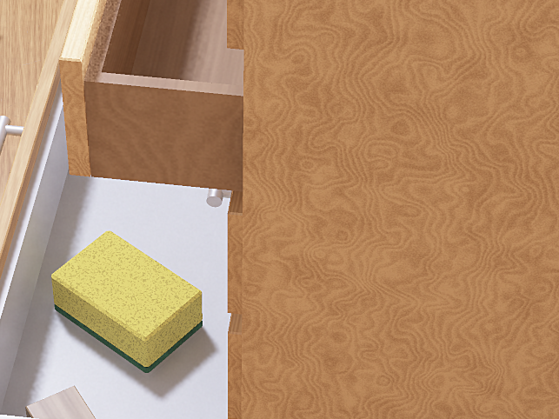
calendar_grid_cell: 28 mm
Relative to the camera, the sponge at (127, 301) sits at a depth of 1330 mm.
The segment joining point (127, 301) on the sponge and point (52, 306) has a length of 77 mm.
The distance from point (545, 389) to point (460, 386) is 50 mm.
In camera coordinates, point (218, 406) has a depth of 1316 mm.
